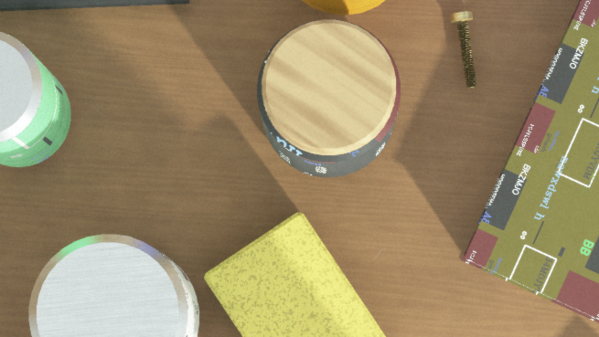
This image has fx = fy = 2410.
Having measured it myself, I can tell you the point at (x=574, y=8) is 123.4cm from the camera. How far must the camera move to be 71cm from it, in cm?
52.4cm
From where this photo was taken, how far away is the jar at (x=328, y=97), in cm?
About 111.1cm
